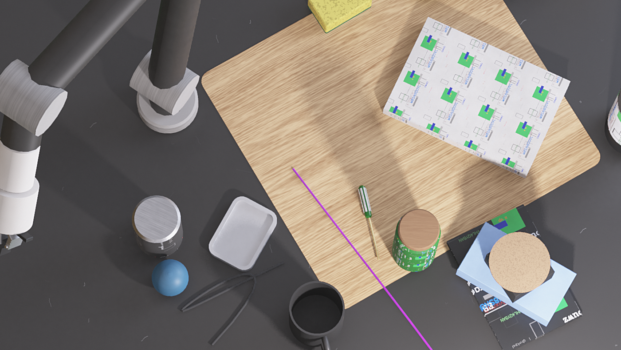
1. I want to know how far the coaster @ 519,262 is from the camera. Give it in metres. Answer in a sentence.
The coaster @ 519,262 sits about 3.76 m away.
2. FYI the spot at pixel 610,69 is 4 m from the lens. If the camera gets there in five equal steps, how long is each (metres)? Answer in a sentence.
Going by the figure you gave, it's 0.8 m.
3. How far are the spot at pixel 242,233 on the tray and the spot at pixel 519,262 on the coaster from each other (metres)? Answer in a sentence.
It comes to 0.44 m.
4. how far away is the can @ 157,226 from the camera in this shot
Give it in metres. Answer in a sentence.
That's 3.81 m.
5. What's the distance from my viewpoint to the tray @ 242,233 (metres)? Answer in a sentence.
The depth is 3.92 m.
